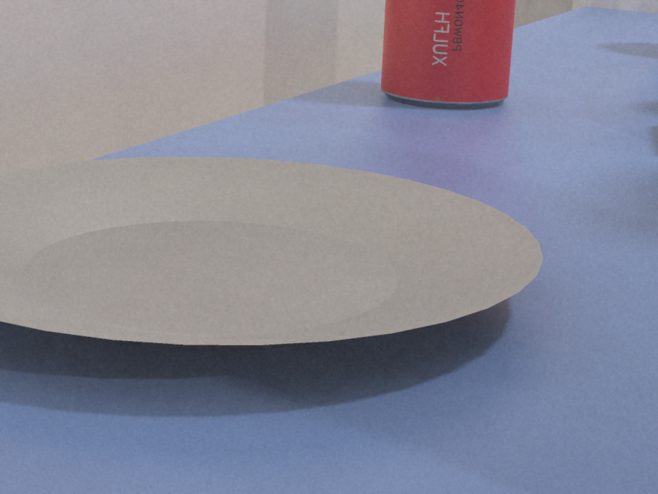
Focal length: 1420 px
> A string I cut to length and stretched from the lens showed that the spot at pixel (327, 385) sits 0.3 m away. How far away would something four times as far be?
1.2 m
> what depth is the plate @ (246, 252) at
0.38 m
